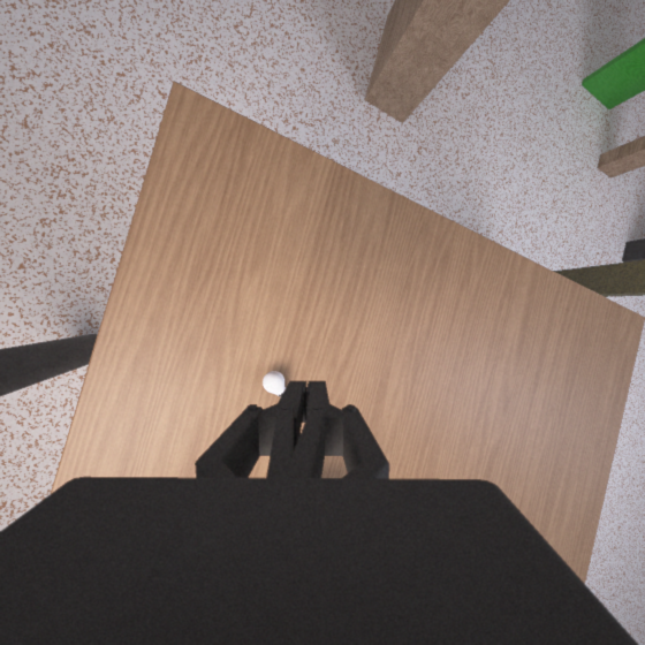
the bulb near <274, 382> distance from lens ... 29.4 centimetres
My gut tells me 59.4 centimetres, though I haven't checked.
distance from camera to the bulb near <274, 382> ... 29.4 centimetres
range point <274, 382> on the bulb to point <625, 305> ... 249.3 centimetres
